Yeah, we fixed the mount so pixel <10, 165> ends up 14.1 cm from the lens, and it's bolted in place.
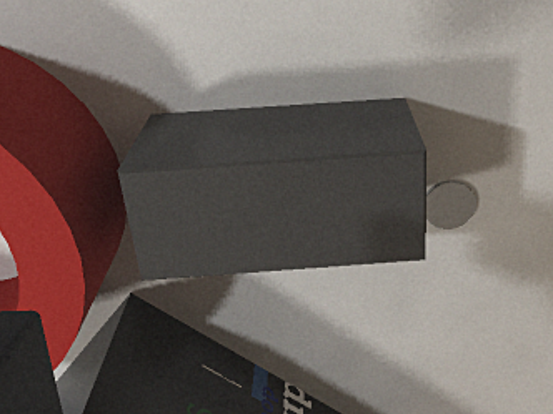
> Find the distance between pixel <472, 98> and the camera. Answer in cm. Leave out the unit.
16.9
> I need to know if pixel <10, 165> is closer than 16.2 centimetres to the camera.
Yes
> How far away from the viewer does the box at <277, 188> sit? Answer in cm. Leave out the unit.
14.5
